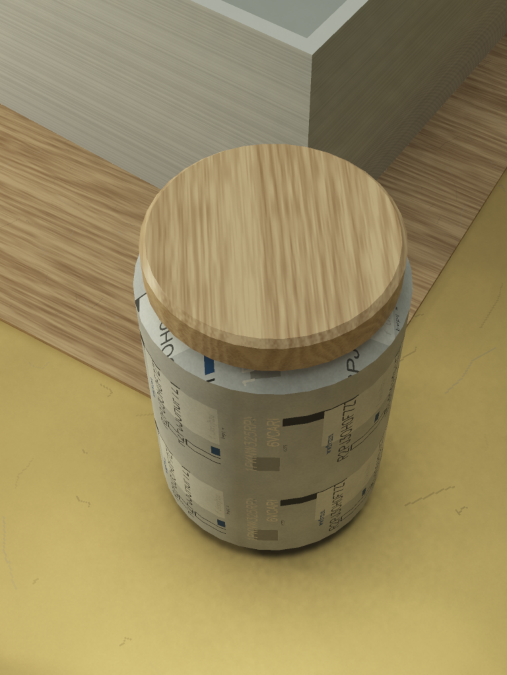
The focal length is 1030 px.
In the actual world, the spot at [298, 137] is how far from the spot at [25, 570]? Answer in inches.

7.8 inches

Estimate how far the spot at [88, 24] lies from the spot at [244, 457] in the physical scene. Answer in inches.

8.6 inches

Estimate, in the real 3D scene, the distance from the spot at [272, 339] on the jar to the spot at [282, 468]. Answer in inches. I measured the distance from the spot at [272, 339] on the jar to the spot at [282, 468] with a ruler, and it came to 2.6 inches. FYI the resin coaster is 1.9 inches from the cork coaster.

2.6 inches

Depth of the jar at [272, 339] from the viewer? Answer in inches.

11.3 inches

